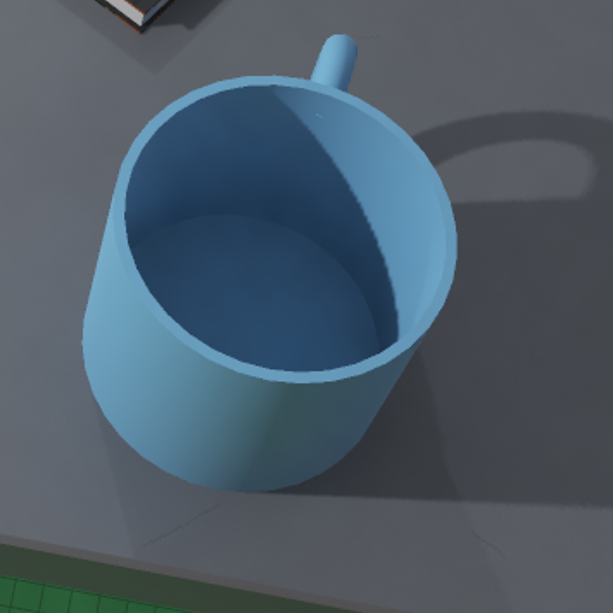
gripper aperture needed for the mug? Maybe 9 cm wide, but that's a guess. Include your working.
Depth: about 50.3 cm
Opposite edges: (90, 386), (434, 170)
Size in pixels = sqrt((434 - 90)^2 + (386 - 170)^2) = 406 px
Focal length: about 1840 px
Physical size = depth * size in pixels / focal length = 50.3 * 406 / 1840 = 11.1 cm
